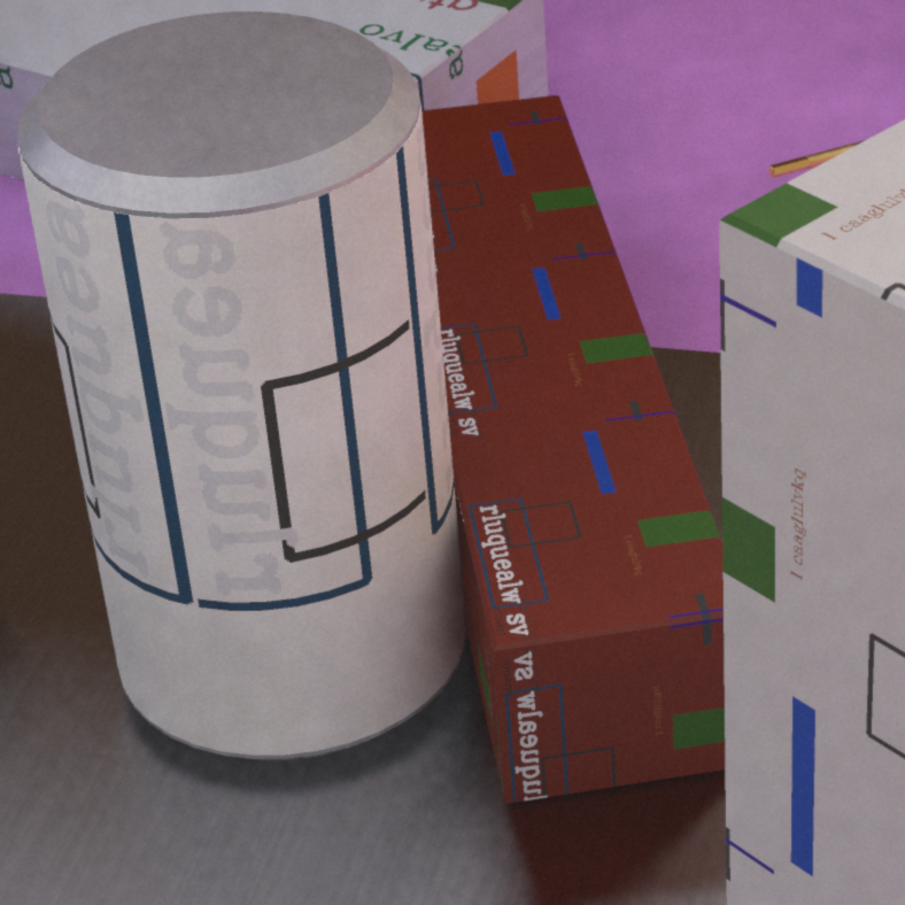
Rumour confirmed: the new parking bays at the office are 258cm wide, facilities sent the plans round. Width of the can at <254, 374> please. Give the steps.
Depth ≈ 43.9 cm
Edges: (70, 421), (441, 349)
Size in the image = √((441 - 70)² + (421 - 349)²) = 378 px
Focal length ≈ 2560 px
Physical size = depth × size in the image / focal length = 43.9 × 378 / 2560 = 6.5 cm
